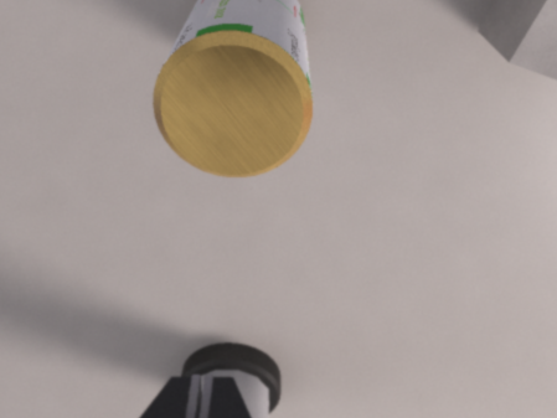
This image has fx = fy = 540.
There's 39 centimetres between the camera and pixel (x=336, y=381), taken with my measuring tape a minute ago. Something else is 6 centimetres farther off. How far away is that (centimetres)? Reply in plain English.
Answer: That would be 45 centimetres.
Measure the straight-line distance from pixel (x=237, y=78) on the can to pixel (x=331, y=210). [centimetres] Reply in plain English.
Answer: The Euclidean distance from pixel (x=237, y=78) on the can to pixel (x=331, y=210) measures 15 centimetres.
